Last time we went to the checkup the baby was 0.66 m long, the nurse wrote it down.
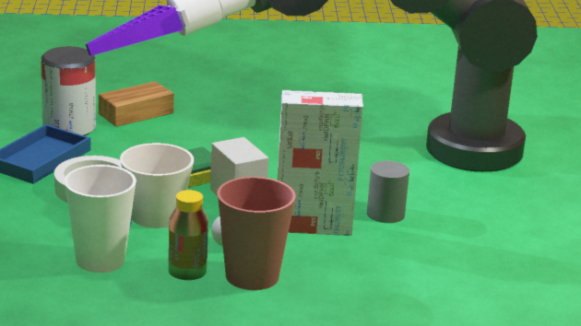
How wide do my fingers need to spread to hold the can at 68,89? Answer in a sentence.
I'd put it at 0.07 m.
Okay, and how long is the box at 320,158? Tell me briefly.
About 0.18 m, I think.
